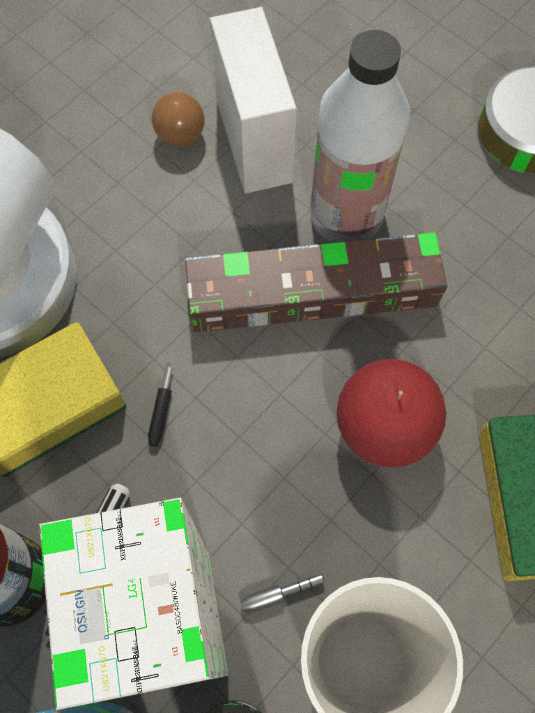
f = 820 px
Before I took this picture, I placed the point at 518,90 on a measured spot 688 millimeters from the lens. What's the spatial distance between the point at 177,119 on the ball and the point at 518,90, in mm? 287 millimeters
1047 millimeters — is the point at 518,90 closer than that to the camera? yes
